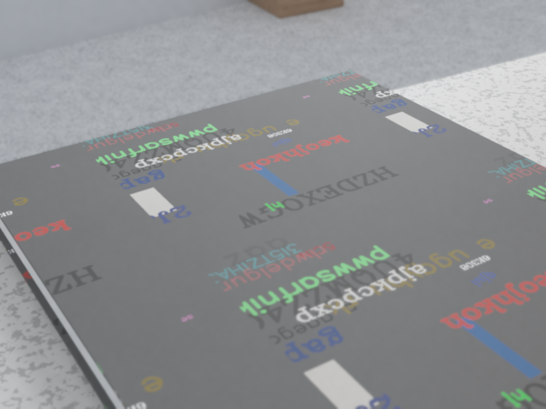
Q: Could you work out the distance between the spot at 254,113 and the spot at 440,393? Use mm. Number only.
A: 123
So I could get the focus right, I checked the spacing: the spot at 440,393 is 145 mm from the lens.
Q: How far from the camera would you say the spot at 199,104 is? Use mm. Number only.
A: 2248
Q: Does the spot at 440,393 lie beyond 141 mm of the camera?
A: Yes
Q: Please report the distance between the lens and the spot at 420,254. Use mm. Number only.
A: 183
